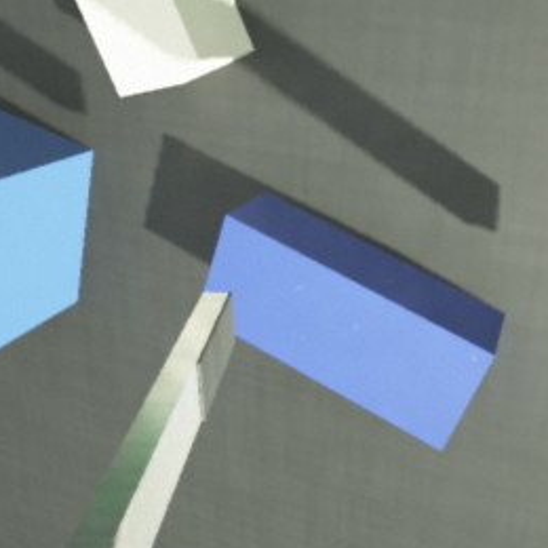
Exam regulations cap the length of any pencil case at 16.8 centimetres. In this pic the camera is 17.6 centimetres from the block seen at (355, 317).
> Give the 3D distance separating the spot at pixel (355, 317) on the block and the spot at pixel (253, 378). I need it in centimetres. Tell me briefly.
It comes to 7.4 centimetres.
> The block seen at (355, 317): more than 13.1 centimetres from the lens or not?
Yes.
